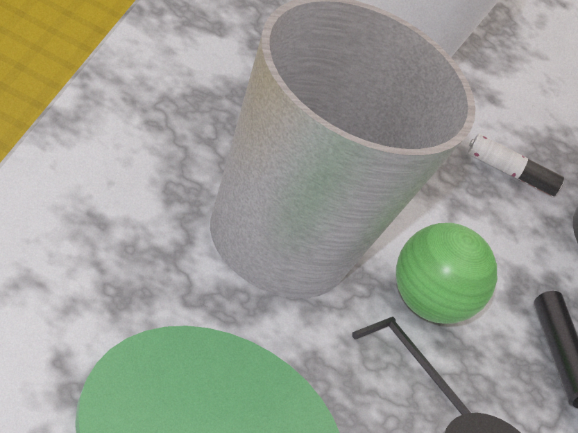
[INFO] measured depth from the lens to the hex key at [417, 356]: 0.582 metres.
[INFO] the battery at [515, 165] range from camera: 0.681 metres.
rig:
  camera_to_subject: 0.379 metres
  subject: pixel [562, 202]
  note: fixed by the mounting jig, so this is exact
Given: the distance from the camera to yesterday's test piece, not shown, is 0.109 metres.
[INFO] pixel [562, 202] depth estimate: 0.379 metres.
